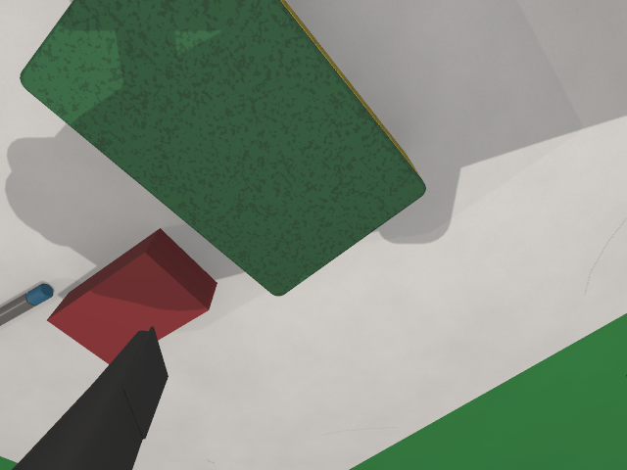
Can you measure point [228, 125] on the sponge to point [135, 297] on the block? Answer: From point [228, 125] on the sponge to point [135, 297] on the block it is 0.096 m.
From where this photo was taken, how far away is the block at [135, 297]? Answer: In camera coordinates, the block at [135, 297] has a depth of 0.178 m.
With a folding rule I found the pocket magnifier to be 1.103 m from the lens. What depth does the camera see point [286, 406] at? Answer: The camera is separated from point [286, 406] by 0.251 m.
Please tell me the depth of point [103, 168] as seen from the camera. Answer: The camera sees point [103, 168] at a depth of 0.168 m.
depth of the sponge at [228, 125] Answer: The camera is separated from the sponge at [228, 125] by 0.127 m.
